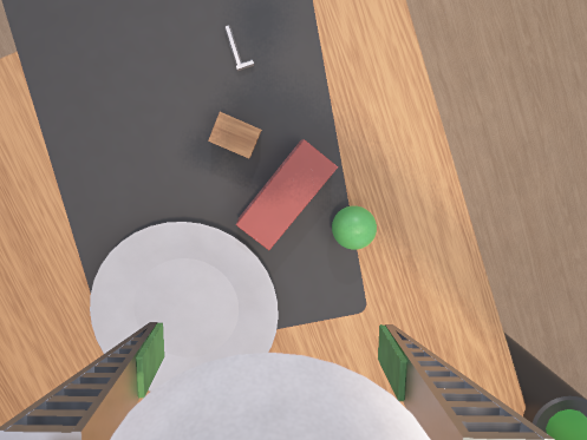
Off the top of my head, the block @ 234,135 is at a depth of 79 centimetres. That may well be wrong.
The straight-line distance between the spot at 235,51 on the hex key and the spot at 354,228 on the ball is 24.4 centimetres.
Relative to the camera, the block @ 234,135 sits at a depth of 43.1 centimetres.
